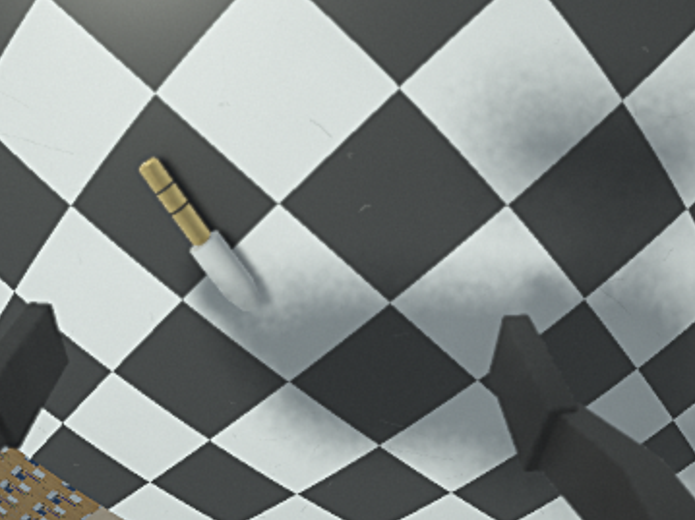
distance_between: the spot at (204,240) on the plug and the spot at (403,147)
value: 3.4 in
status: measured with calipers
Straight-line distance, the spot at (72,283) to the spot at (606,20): 10.2 in.
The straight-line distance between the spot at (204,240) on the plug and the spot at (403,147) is 3.4 in.
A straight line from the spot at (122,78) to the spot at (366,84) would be 3.7 in long.
